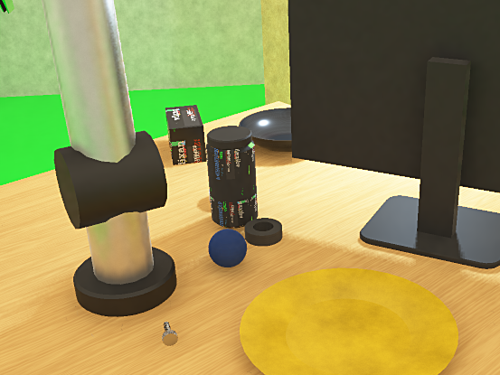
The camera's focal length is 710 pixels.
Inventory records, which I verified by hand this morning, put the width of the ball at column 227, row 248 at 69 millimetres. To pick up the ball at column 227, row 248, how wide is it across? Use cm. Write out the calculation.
Physical size = 6.9 cm (as stated)
So the width is 6.9 cm.
